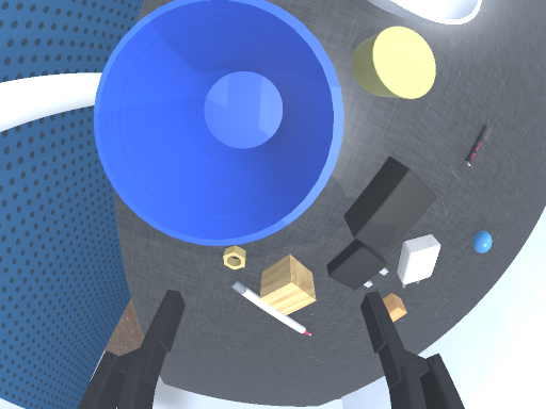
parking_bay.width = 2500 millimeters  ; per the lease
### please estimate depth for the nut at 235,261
The distance from the camera to the nut at 235,261 is 200 millimeters.

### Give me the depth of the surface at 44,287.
The distance from the camera to the surface at 44,287 is 267 millimeters.

